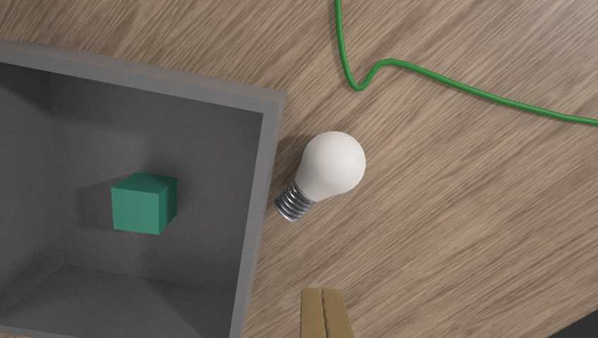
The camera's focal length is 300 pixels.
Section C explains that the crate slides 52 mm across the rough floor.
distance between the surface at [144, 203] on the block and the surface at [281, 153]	113 mm
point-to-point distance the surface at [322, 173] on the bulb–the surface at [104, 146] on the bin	187 mm
